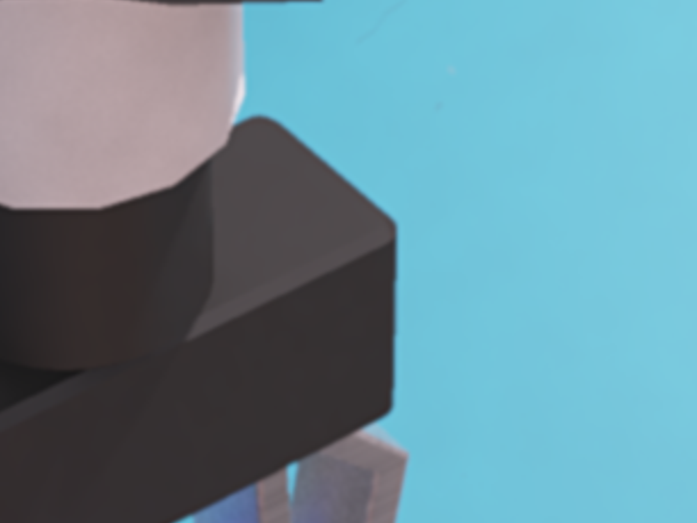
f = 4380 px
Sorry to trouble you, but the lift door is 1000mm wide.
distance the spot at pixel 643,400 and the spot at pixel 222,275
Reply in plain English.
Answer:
The direct distance between the spot at pixel 643,400 and the spot at pixel 222,275 works out to 521mm.
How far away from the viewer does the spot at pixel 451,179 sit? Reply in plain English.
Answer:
The spot at pixel 451,179 has a depth from the camera of 1325mm.
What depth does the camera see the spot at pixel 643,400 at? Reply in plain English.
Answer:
The camera sees the spot at pixel 643,400 at a depth of 1299mm.
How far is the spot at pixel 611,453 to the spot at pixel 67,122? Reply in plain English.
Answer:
Between the spot at pixel 611,453 and the spot at pixel 67,122, the distance is 587mm.
